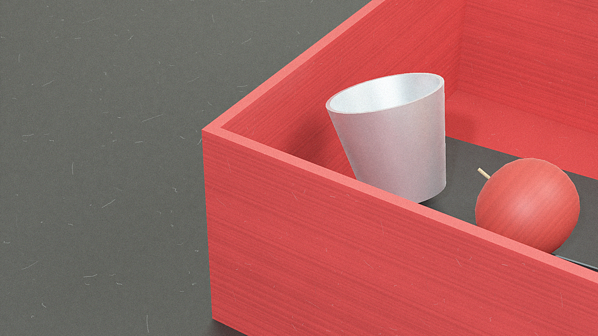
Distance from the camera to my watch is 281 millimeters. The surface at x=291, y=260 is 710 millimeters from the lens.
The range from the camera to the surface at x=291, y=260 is 710 millimeters.
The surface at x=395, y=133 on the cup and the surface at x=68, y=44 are 525 millimeters apart.
